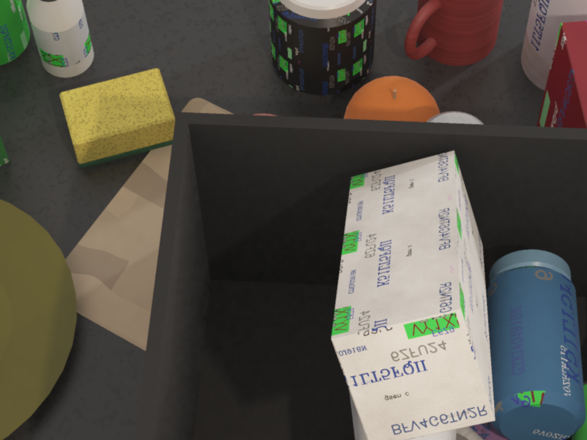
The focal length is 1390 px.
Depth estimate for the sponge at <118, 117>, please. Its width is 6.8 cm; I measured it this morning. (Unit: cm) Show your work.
Actual size = 6.8 cm (as stated)
Endpoints: (69, 130), (170, 104)
Apparent size = √((170 − 69)² + (130 − 104)²) = 104 px
Distance = focal length × actual size ÷ apparent size = 1390 × 6.8 ÷ 104 = 90.9 cm
